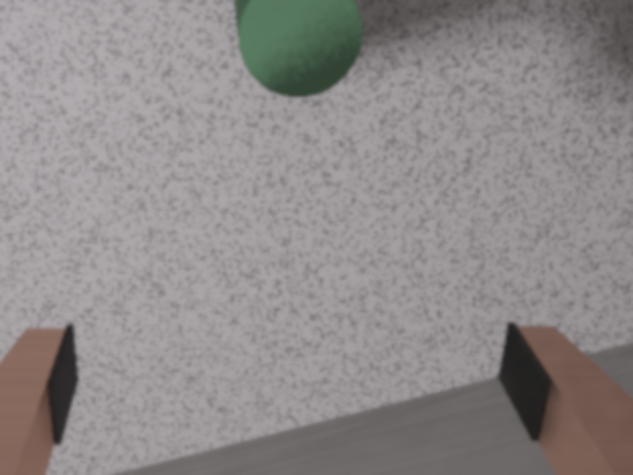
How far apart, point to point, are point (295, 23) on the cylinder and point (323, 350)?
17.5 centimetres
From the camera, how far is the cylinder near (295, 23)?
25 centimetres
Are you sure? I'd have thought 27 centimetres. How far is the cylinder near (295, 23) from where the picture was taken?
25 centimetres
